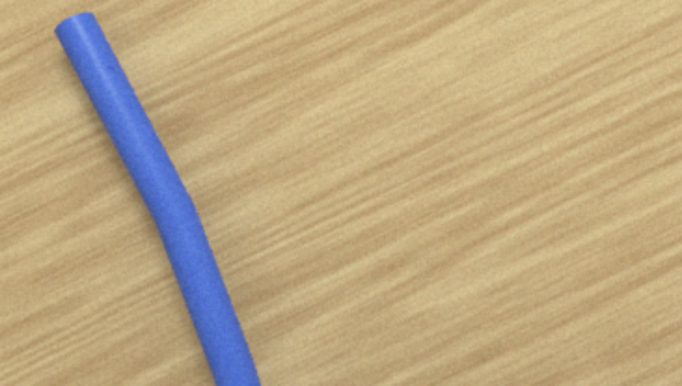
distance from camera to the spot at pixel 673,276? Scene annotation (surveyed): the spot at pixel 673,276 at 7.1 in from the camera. 7.1 in
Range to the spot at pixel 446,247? 7.2 in
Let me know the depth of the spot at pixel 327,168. 7.2 in
